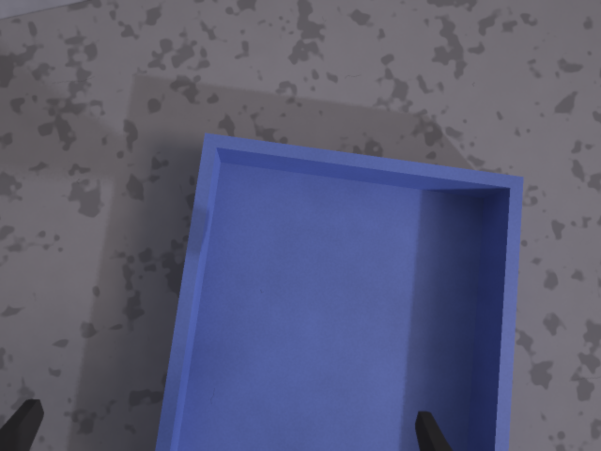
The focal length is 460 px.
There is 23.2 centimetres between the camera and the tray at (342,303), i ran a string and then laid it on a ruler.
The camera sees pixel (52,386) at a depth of 21.8 centimetres.
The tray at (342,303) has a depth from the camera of 23.2 centimetres.
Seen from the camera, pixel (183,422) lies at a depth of 21.7 centimetres.
